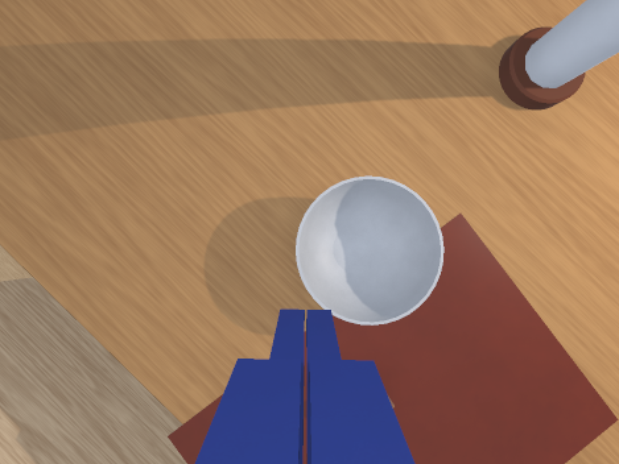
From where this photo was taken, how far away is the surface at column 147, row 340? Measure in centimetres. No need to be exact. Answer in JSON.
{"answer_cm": 33}
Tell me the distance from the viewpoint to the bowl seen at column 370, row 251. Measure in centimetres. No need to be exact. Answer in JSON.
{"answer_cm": 35}
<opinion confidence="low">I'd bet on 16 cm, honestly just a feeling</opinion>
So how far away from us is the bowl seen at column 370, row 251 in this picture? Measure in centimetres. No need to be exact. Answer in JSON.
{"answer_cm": 35}
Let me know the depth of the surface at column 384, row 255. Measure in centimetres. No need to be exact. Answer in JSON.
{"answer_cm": 35}
